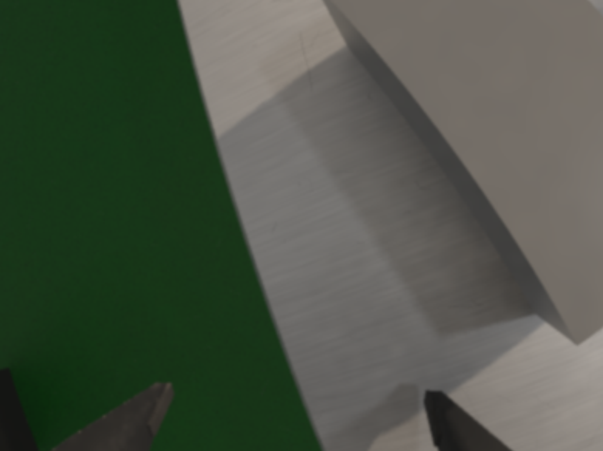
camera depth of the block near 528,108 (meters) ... 0.068
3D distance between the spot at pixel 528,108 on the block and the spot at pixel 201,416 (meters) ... 1.014
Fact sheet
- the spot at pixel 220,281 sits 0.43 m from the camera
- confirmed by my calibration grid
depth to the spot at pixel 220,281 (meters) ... 0.43
